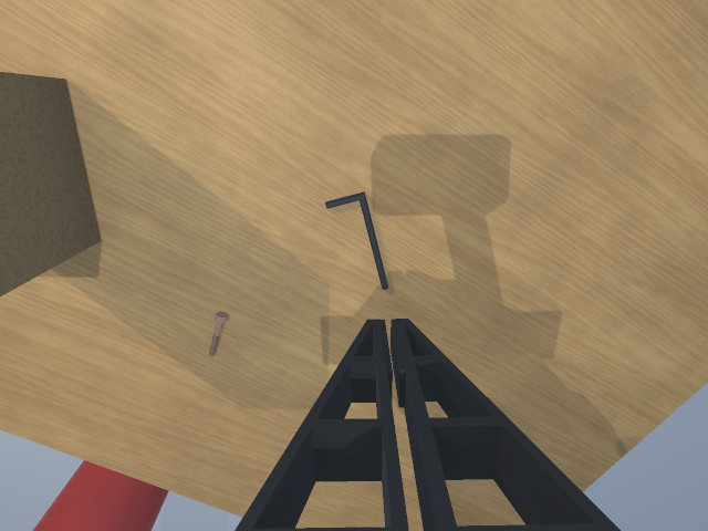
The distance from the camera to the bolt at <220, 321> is 24.4 cm.
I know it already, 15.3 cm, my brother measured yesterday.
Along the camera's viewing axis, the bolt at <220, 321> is 15.3 cm out.
